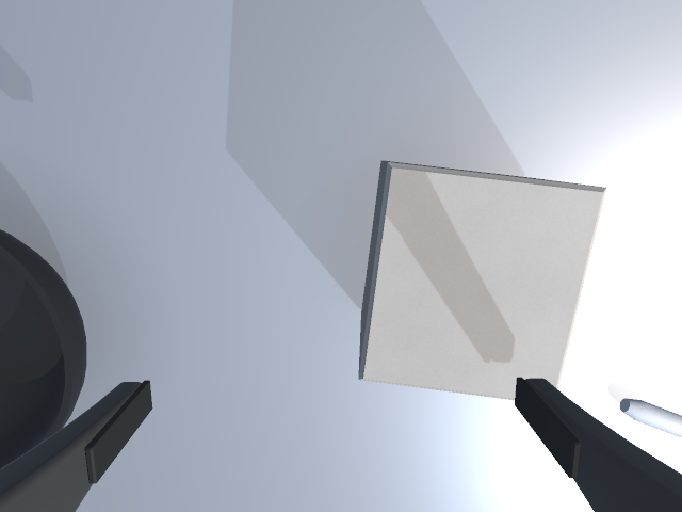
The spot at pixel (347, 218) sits 19.8 centimetres from the camera.
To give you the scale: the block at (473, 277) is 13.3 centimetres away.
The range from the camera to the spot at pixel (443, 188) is 12.8 centimetres.
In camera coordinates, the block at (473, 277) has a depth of 13.3 centimetres.
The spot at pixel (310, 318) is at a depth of 20.9 centimetres.
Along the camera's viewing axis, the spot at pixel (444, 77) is 18.3 centimetres out.
